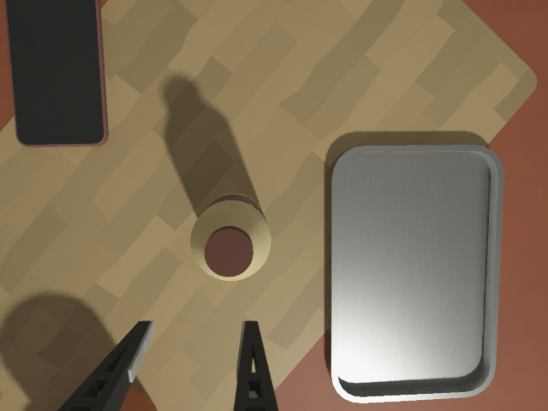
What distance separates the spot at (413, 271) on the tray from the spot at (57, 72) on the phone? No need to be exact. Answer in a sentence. As the crow flies, the spot at (413, 271) on the tray to the spot at (57, 72) on the phone is 0.36 m.
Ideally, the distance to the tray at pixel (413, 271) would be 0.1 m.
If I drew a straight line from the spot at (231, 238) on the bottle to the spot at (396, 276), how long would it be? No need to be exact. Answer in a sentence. The straight-line distance between the spot at (231, 238) on the bottle and the spot at (396, 276) is 0.2 m.
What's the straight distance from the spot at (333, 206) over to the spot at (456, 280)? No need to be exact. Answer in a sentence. In the real scene, the spot at (333, 206) and the spot at (456, 280) are separated by 0.14 m, point to point.
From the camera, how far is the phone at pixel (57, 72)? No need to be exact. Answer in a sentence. The distance from the camera to the phone at pixel (57, 72) is 0.34 m.
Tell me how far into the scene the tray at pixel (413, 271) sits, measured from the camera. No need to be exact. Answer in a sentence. The distance between the lens and the tray at pixel (413, 271) is 0.39 m.
